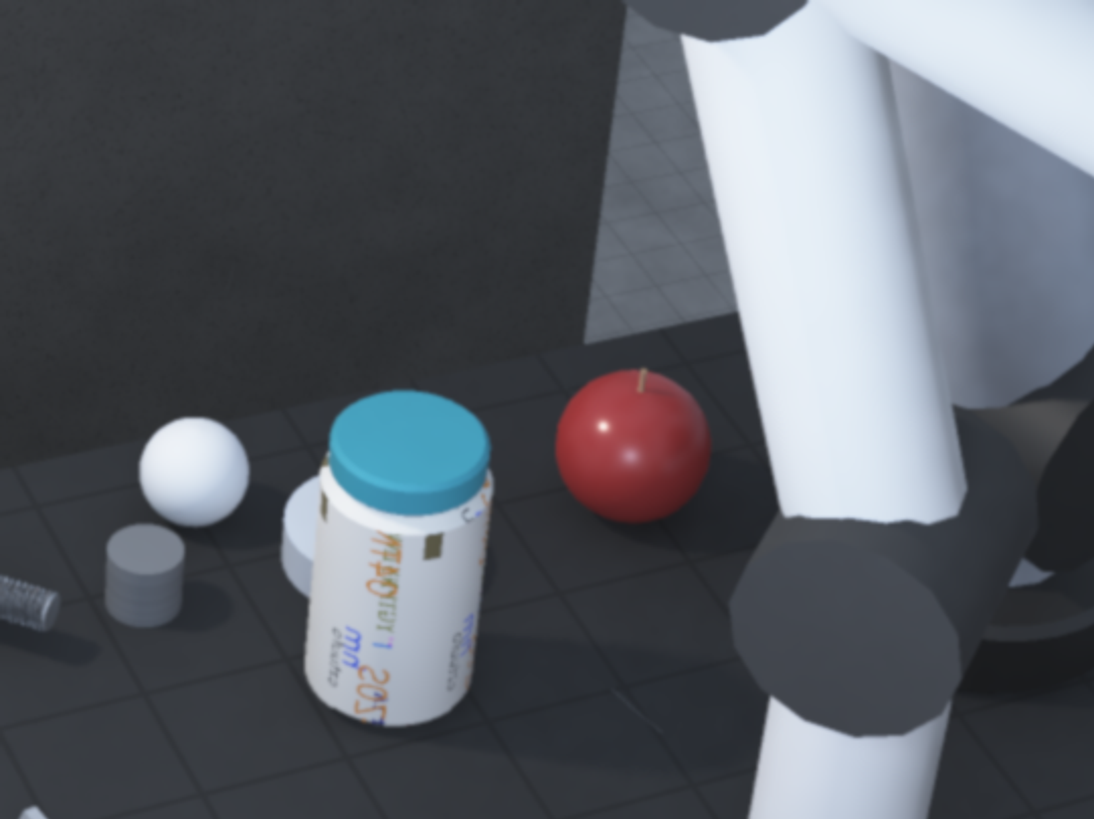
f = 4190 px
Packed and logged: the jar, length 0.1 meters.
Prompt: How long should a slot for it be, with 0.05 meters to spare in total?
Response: 0.15 meters

